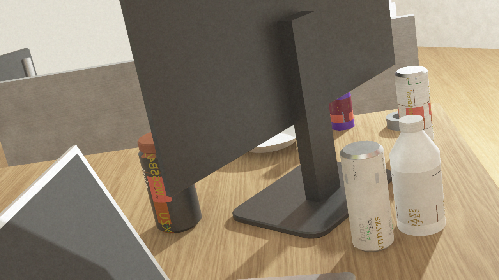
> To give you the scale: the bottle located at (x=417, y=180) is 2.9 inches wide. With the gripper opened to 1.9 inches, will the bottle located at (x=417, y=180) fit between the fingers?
nope
